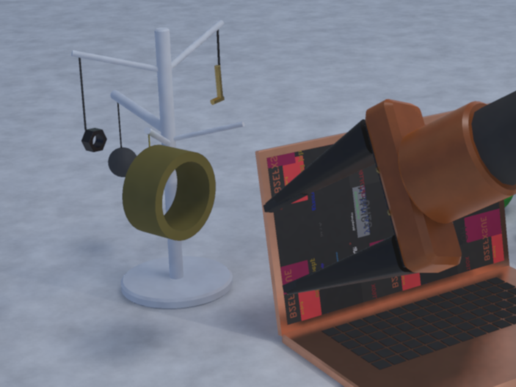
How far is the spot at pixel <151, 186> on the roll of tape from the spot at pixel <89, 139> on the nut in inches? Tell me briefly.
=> About 7.5 inches apart.
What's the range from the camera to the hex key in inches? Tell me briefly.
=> About 56.7 inches.
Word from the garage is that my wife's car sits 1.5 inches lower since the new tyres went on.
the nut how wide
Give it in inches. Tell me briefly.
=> About 1.1 inches.
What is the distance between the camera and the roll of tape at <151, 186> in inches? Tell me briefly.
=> 46.6 inches or so.
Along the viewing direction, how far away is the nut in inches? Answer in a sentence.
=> That's 52.8 inches.
